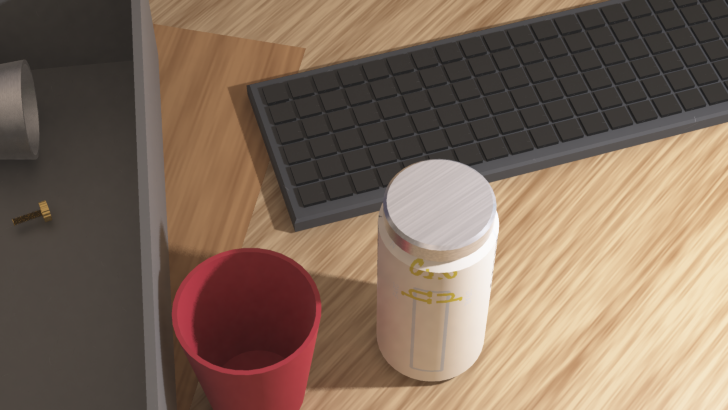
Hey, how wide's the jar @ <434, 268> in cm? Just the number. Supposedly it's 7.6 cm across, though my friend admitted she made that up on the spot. 6.7
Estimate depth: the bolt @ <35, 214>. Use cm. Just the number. 96.3
